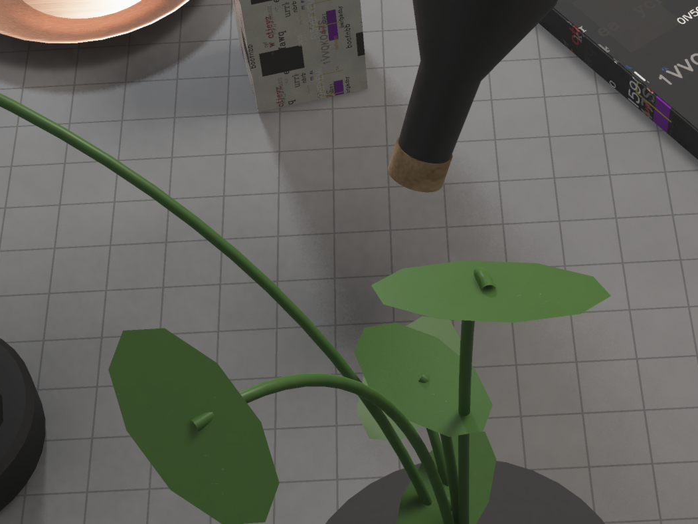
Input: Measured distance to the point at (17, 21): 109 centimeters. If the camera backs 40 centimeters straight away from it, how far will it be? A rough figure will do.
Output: 149 centimeters
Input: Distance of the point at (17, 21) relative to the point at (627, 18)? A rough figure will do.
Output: approx. 40 centimeters
